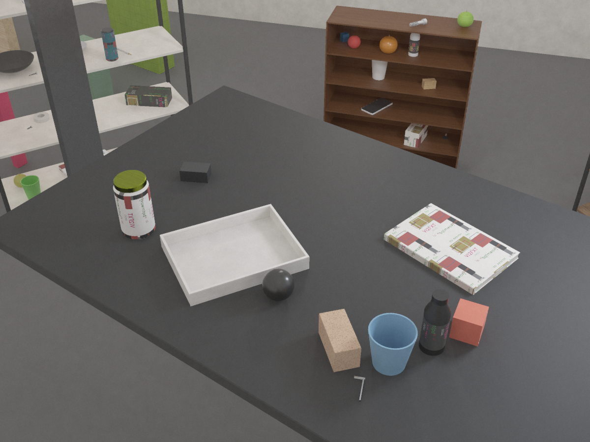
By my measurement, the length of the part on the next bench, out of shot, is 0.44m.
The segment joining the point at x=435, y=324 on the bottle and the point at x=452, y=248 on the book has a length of 0.32m.
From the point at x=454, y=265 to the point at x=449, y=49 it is 1.86m.
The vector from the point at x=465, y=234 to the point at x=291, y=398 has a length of 0.59m.
